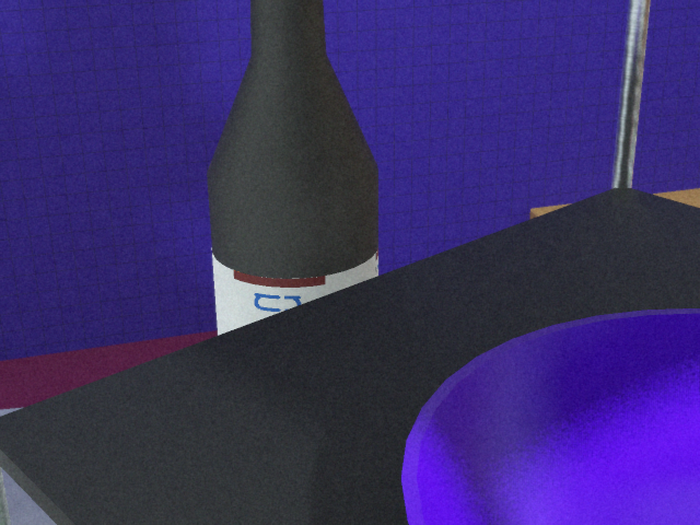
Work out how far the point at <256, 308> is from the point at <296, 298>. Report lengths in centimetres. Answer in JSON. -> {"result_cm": 2}
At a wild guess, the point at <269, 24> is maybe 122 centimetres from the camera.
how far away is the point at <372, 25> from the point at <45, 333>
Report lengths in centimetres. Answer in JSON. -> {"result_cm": 115}
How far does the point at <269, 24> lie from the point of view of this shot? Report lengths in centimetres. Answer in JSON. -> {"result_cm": 42}
